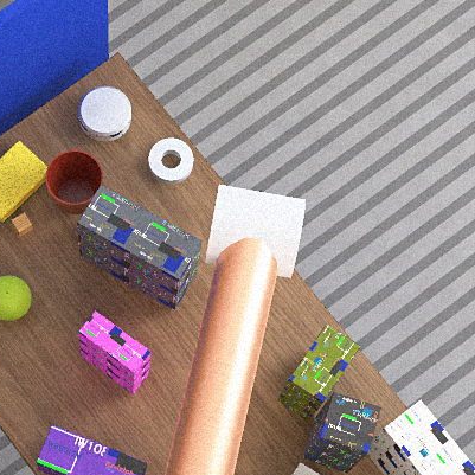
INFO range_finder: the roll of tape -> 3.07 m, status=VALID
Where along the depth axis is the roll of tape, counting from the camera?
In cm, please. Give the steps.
Depth ≈ 307.0 cm (your figure)
Answer: 307.0 cm
